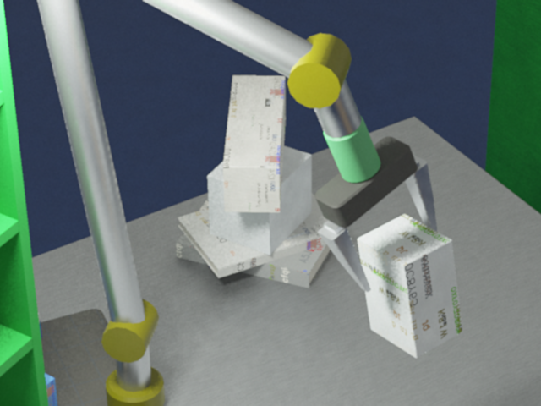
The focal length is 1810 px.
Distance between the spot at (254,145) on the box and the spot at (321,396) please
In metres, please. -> About 0.32 m apart.
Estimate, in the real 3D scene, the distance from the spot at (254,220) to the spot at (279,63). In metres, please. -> It comes to 0.55 m.
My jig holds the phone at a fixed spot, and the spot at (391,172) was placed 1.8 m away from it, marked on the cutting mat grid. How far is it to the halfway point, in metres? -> It works out to 0.9 m.
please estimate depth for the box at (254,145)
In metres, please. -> The camera is 2.17 m from the box at (254,145).
